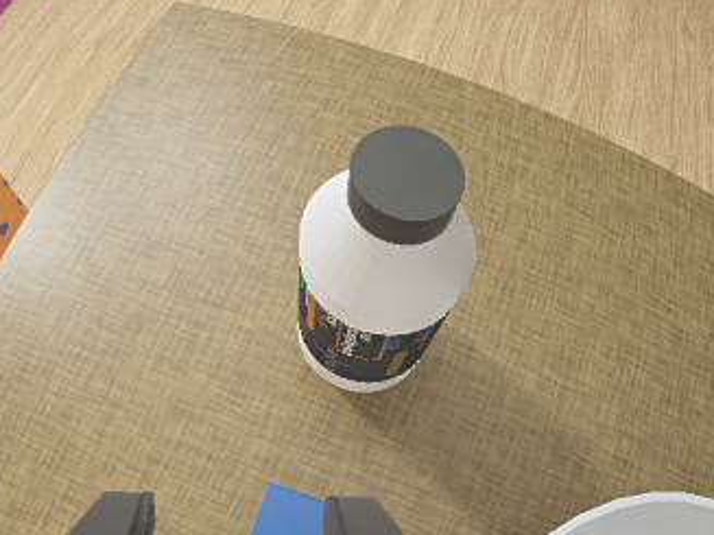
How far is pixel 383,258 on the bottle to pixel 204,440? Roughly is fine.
12 cm.
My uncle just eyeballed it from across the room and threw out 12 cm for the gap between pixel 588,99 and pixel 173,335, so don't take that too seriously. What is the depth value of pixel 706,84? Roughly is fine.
134 cm.
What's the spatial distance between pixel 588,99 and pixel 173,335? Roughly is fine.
122 cm.
